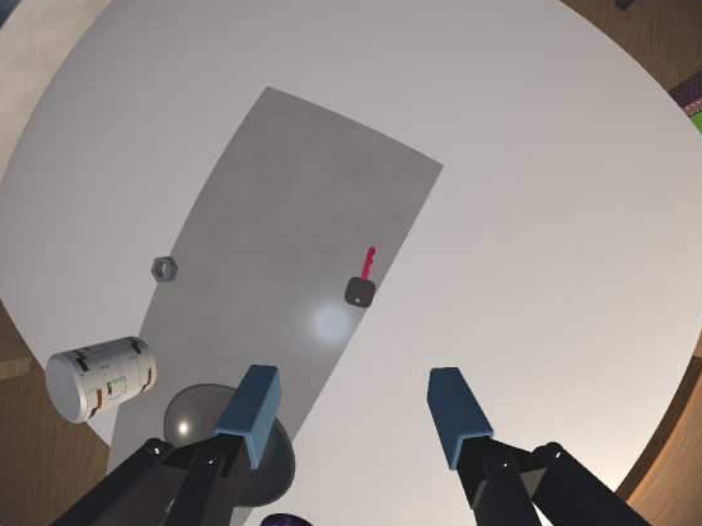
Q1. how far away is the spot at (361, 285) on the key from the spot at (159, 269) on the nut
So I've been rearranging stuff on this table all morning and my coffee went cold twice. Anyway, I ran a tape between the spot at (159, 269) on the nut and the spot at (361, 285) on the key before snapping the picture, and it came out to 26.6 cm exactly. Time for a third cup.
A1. 26.6 cm

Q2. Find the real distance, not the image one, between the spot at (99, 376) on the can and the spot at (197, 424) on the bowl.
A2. 15.1 cm

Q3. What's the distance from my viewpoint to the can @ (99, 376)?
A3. 26.2 cm

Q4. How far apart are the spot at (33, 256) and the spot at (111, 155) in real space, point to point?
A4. 27.1 cm

